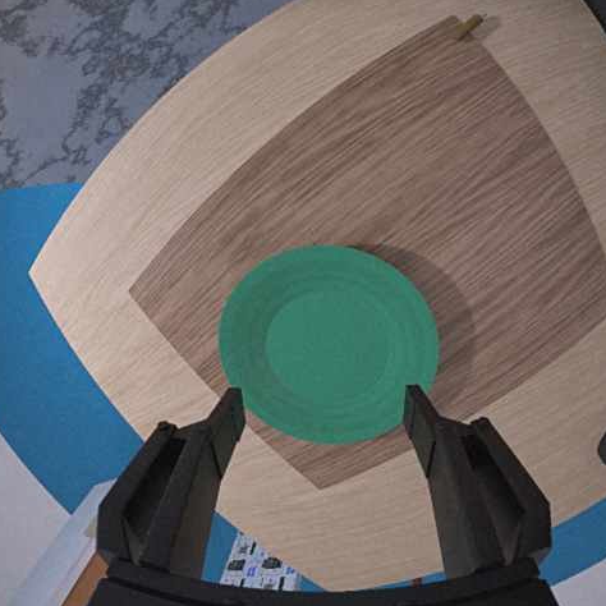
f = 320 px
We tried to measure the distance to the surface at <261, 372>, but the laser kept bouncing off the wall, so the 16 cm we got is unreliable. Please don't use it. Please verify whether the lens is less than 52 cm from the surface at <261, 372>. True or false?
True.
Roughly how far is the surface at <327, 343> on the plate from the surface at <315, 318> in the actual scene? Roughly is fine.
I get 3 cm.
